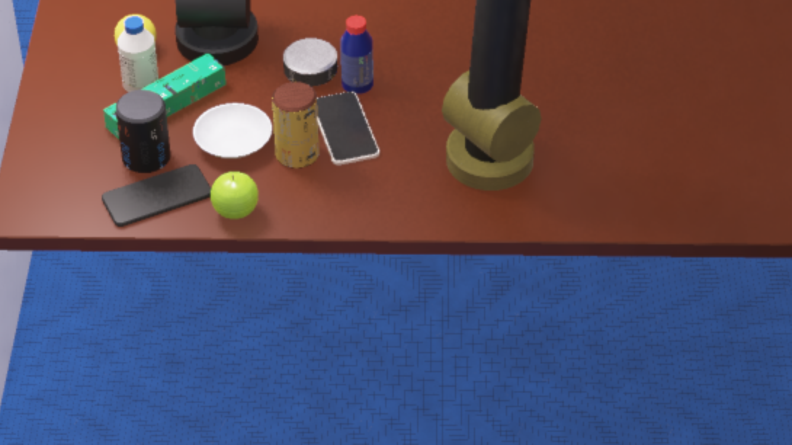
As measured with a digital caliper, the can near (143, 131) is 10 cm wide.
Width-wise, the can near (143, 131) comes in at 10 cm.
